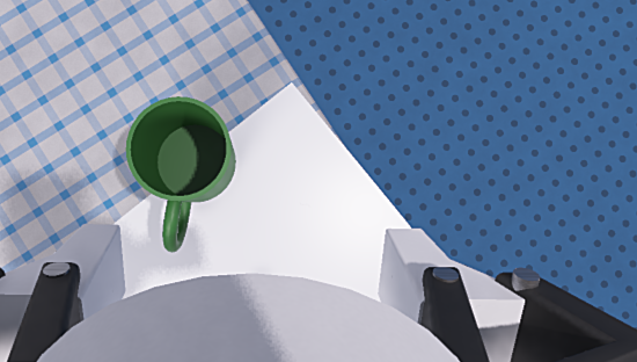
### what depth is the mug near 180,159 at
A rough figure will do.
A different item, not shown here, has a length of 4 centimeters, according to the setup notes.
41 centimeters

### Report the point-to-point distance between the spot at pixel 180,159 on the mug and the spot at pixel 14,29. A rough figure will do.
18 centimeters

